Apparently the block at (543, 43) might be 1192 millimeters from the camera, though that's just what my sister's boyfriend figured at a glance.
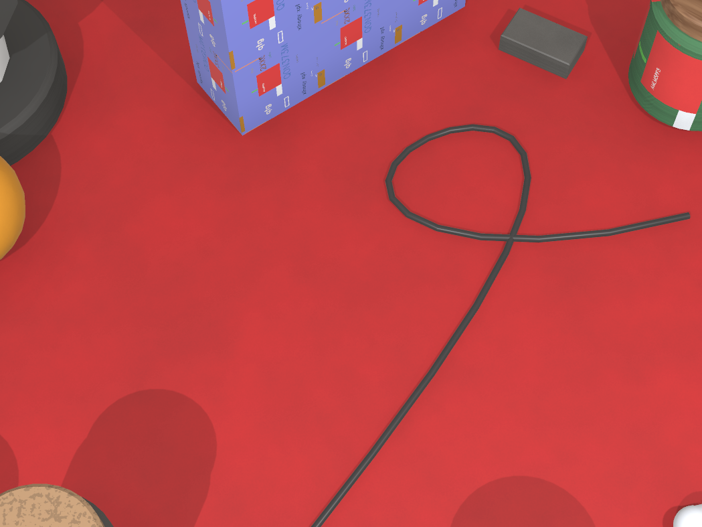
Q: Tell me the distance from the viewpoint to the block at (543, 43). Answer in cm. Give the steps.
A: Real span ≈ 3.2 cm
Edge pixels: (533, 64), (551, 21)
Span in the image = √((551 - 533)² + (64 - 21)²) = 47 px
Focal length ≈ 1140 px
Depth = focal length × real span / span in the image = 1140 × 3.2 / 47 = 77.6 cm
